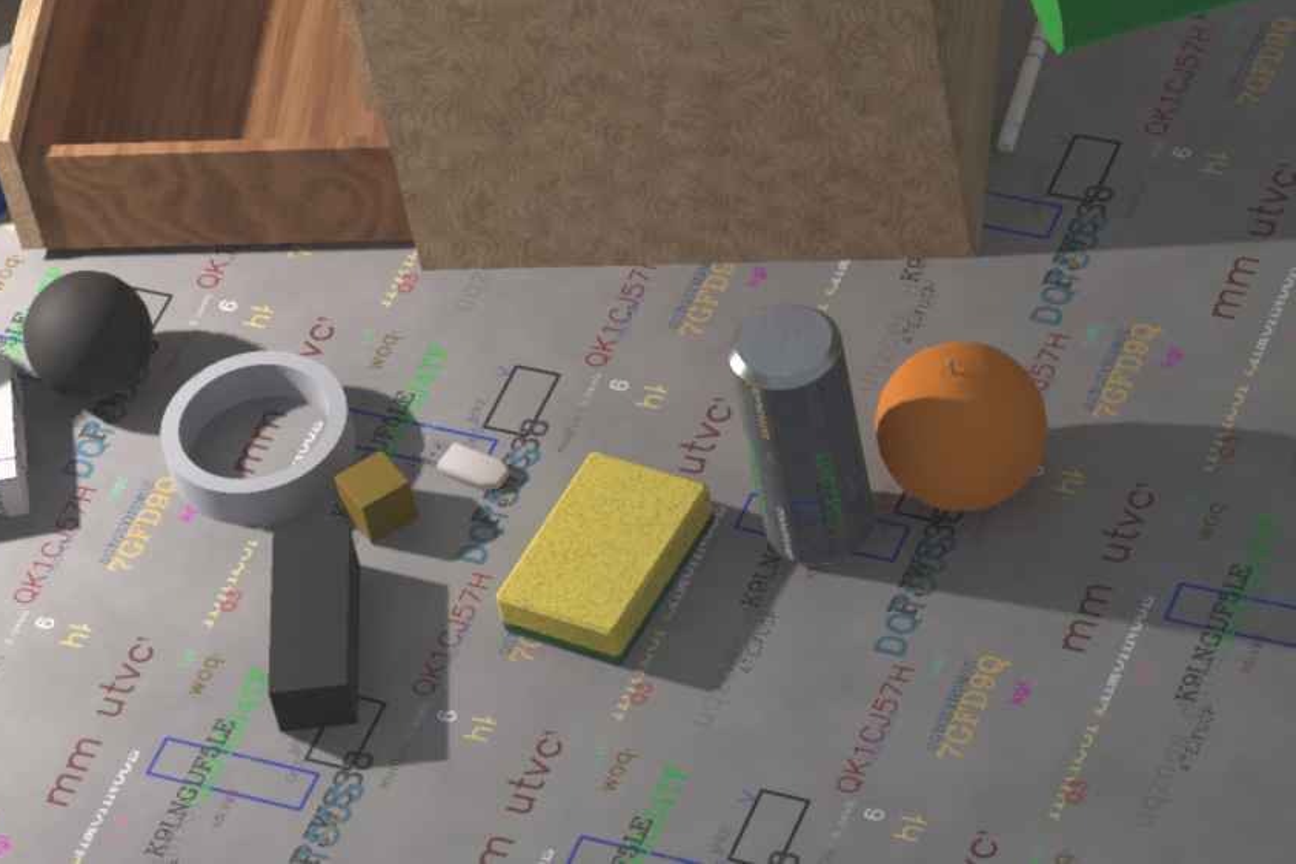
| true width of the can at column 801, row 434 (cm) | 5 |
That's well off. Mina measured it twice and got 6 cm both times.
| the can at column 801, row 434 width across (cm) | 6 |
